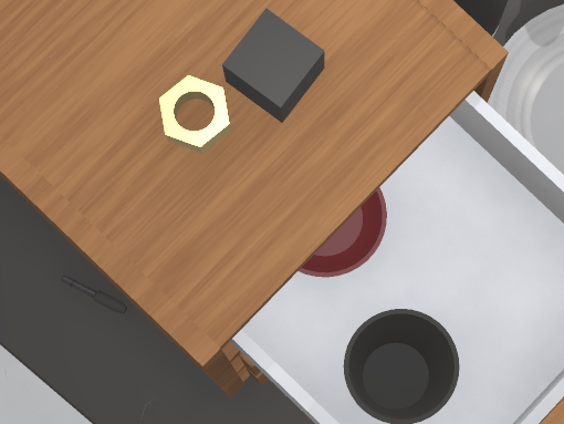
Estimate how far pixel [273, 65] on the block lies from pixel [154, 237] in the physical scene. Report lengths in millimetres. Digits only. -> 126
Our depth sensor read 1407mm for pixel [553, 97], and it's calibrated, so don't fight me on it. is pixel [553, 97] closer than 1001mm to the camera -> Nope.
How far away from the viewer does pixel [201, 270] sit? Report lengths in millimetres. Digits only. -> 1058
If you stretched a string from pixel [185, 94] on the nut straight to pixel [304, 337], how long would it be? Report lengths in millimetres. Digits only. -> 193
